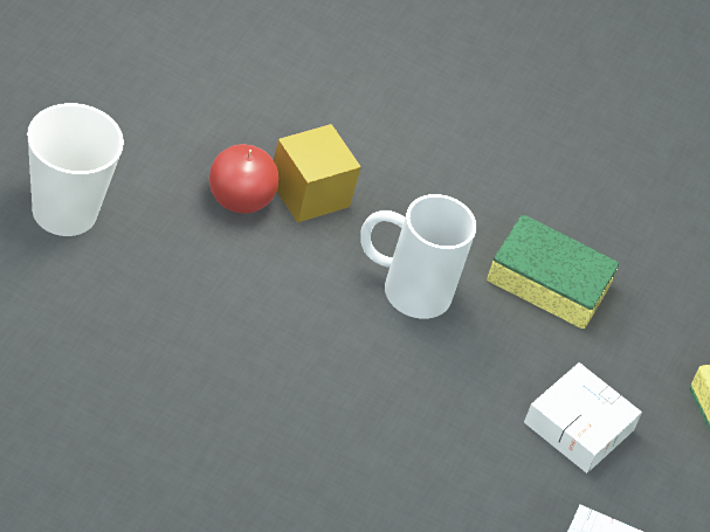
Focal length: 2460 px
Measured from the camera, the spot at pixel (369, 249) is 235 cm away.
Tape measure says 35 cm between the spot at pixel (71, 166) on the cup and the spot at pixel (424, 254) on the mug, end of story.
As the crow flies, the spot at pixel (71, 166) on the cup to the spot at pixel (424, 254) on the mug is 35 cm.
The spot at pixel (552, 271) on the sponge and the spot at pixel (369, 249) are 18 cm apart.
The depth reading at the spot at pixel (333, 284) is 236 cm.
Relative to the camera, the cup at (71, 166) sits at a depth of 236 cm.
